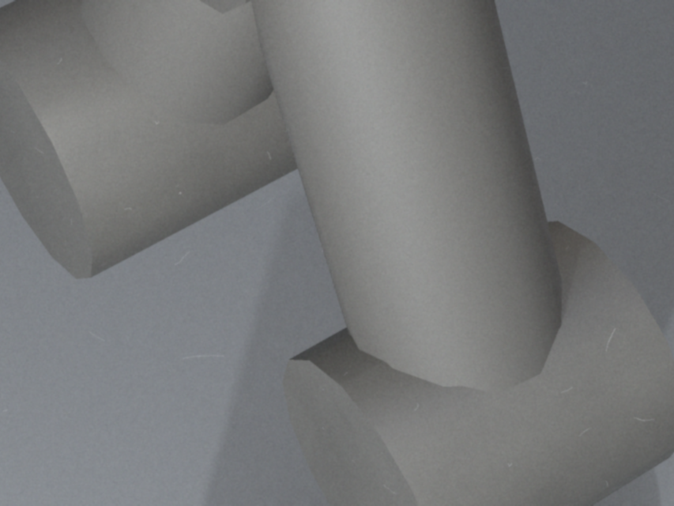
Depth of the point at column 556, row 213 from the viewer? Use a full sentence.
The scene depth at the point at column 556, row 213 is 111.3 centimeters.
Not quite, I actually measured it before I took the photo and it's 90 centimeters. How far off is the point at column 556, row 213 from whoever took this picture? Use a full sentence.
Relative to the camera, the point at column 556, row 213 sits at a depth of 90 centimeters.
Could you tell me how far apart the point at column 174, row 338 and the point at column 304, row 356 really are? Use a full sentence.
From the point at column 174, row 338 to the point at column 304, row 356 it is 21.8 centimeters.
